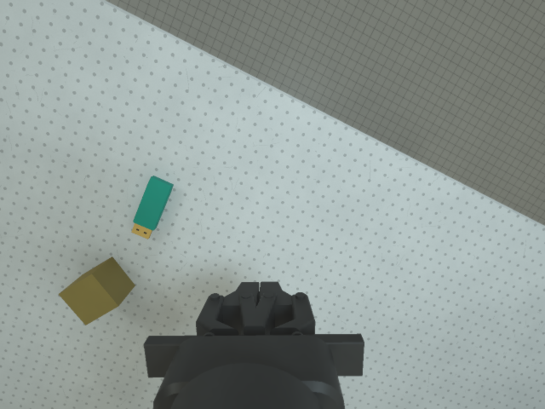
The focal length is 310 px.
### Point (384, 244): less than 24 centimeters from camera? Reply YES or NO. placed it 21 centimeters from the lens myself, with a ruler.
YES

